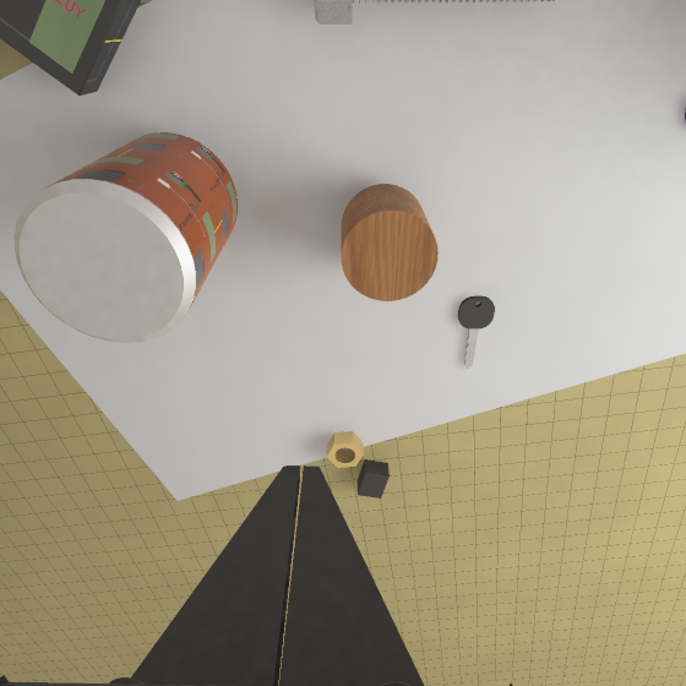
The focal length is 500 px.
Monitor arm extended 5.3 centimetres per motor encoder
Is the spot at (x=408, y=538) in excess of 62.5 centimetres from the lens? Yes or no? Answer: no
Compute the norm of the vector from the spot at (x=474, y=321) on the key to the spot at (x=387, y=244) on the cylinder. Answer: 11 centimetres
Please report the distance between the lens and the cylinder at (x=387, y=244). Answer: 26.4 centimetres
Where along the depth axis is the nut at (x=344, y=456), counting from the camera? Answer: 40.7 centimetres
